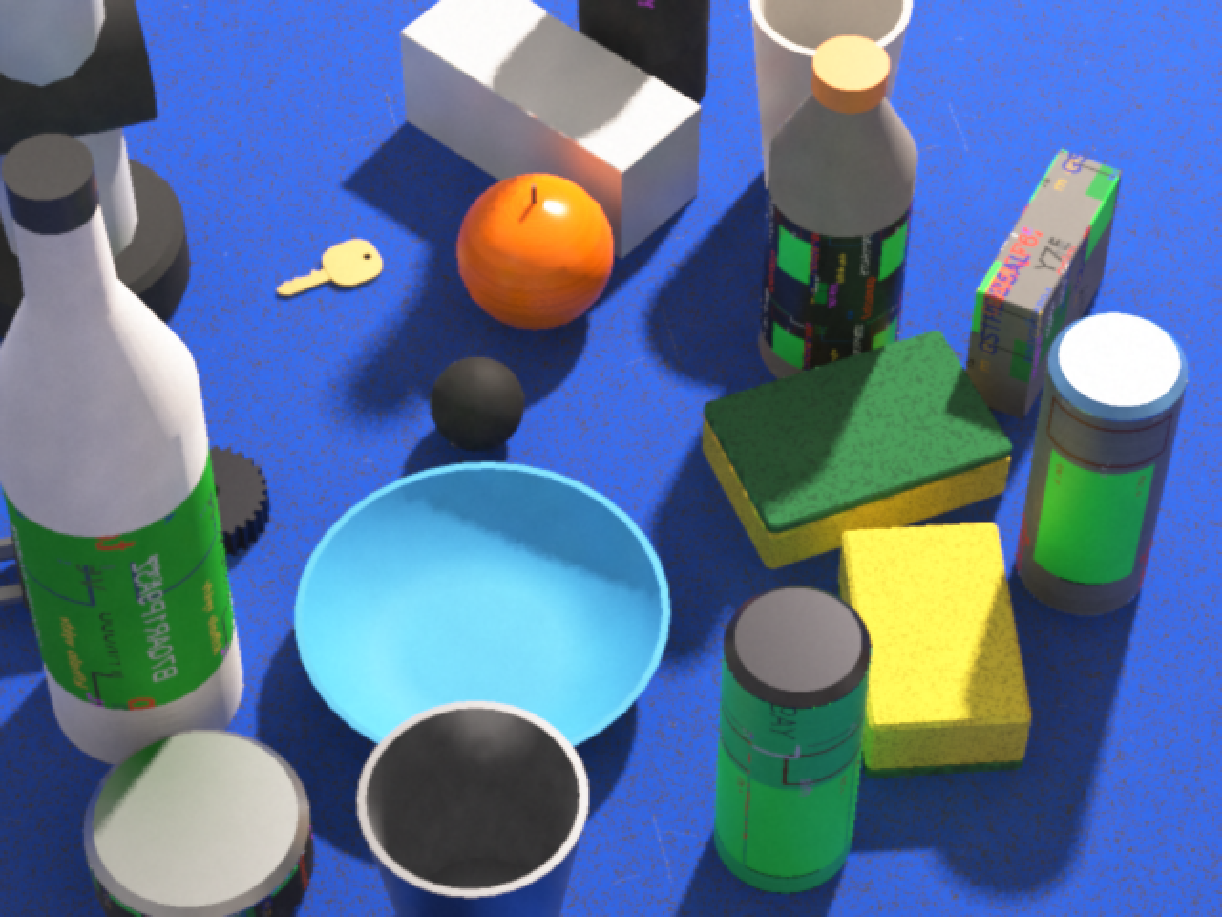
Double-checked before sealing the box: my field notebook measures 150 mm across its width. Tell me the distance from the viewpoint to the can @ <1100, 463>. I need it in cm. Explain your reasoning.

Physical size ~ 5.2 cm
Edge pixels: (1033, 451), (1166, 478)
Apparent size = sqrt((1166 - 1033)**2 + (478 - 451)**2) = 136 px
Focal length ~ 3270 px
Depth = focal length * physical size / apparent size = 3270 * 5.2 / 136 = 125.0 cm
